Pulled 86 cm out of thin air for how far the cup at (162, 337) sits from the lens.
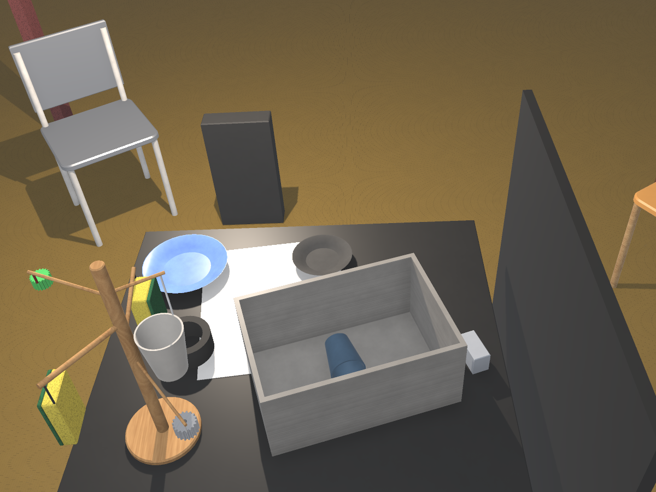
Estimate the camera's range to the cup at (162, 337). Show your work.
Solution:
Real span ≈ 11.5 cm
Edge pixels: (148, 316), (185, 373)
Span in pixels = √((185 − 148)² + (373 − 316)²) = 68 px
Focal length ≈ 670 px
Distance = focal length × real span / span in pixels = 670 × 11.5 / 68 = 113.3 cm
